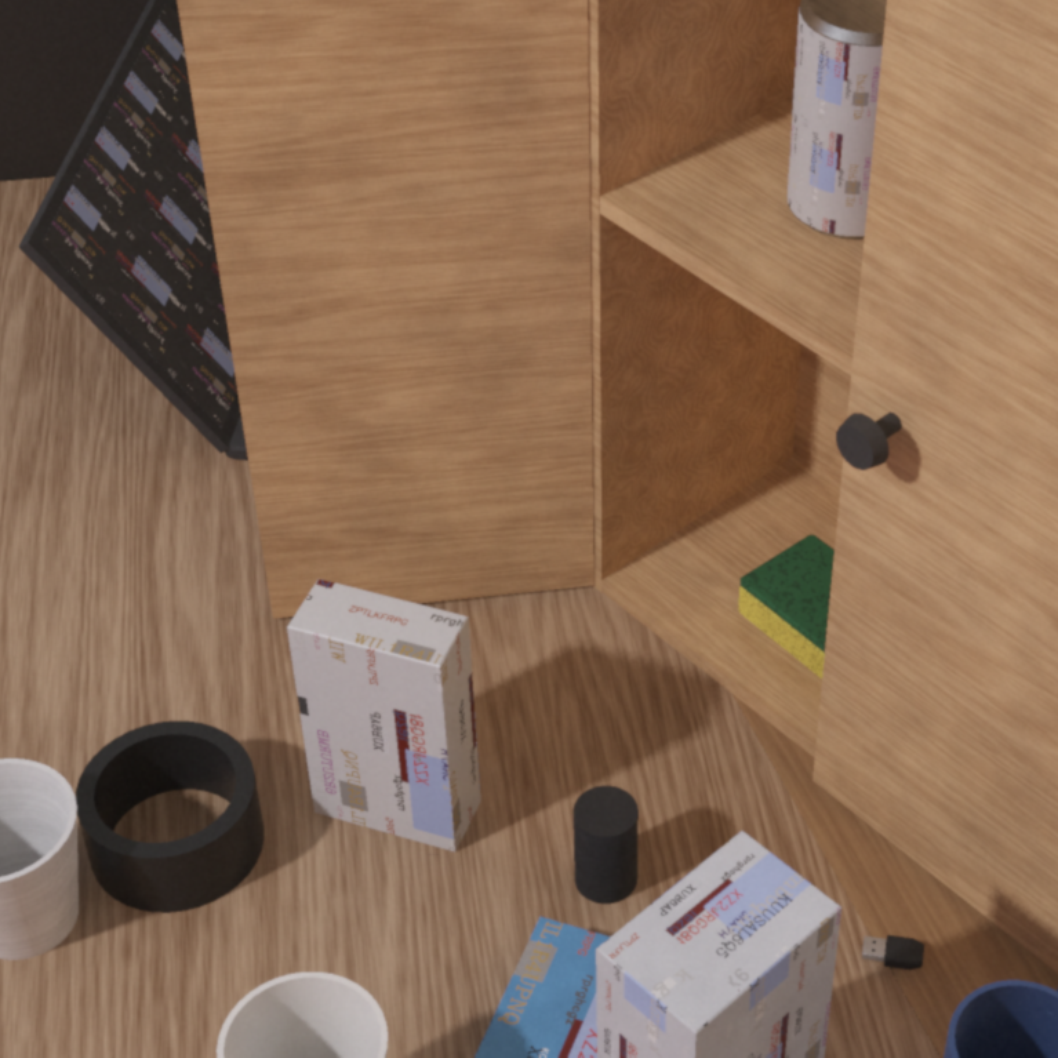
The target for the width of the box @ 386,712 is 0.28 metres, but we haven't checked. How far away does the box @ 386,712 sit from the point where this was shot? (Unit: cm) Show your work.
Physical size ≈ 9.4 cm
Endpoints: (302, 720), (474, 709)
Apparent size = √((474 − 302)² + (720 − 709)²) = 172 px
Focal length ≈ 2170 px
Distance from the camera = focal length × physical size / apparent size = 2170 × 9.4 / 172 = 118.6 cm
